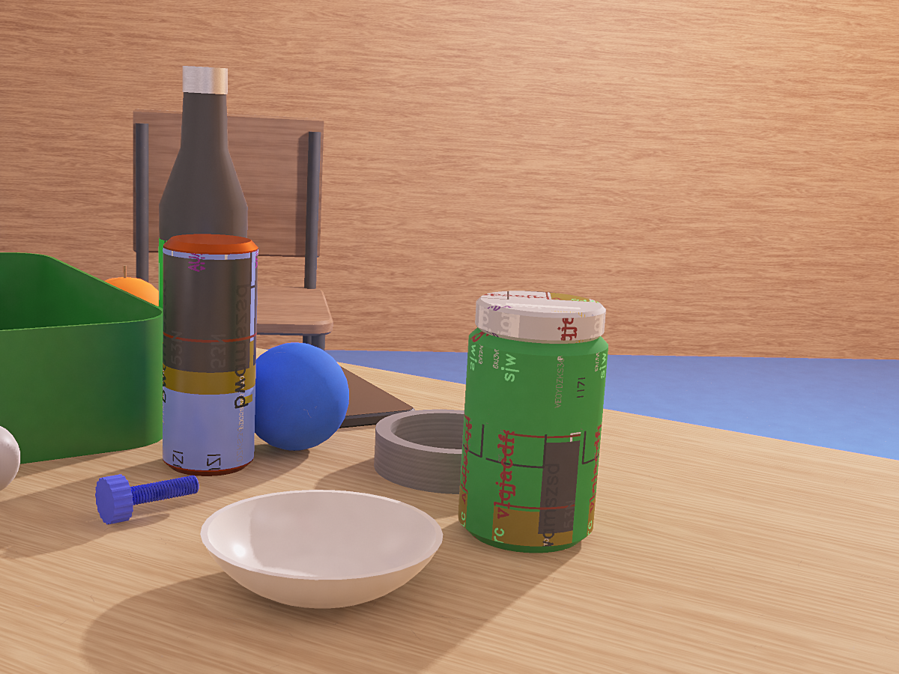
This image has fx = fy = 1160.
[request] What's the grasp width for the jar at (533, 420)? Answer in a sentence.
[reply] The width of the jar at (533, 420) is 6.9 centimeters.
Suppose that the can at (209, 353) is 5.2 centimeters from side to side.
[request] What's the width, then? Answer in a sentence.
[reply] Measured across, the can at (209, 353) comes to 5.2 centimeters.
